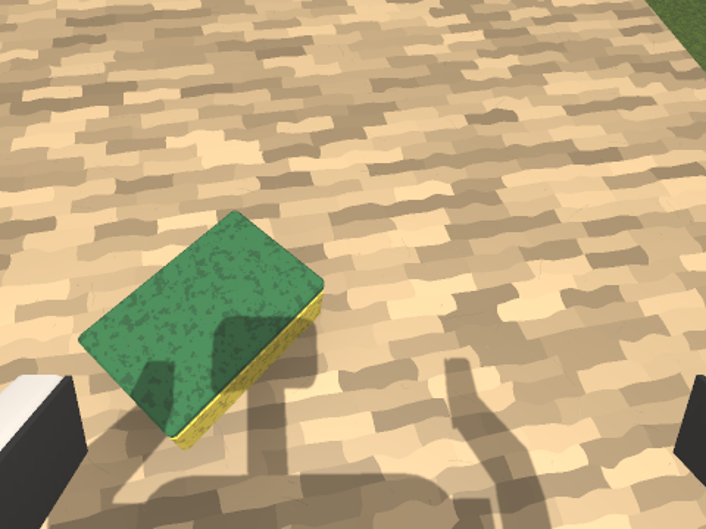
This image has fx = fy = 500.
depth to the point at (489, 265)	10 inches
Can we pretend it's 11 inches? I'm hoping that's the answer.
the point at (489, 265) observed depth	10 inches
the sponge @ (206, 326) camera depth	8 inches
